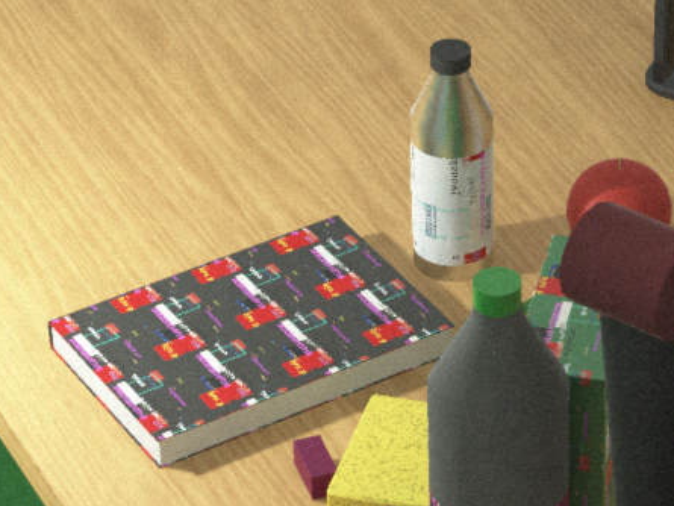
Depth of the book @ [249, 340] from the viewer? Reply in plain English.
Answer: Somewhere near 2.59 m.
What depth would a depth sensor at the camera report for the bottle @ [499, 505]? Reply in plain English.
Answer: Roughly 2.2 m.
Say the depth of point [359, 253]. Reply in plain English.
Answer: Depth: 2.67 m.
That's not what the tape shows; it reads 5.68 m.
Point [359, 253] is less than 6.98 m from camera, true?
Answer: yep
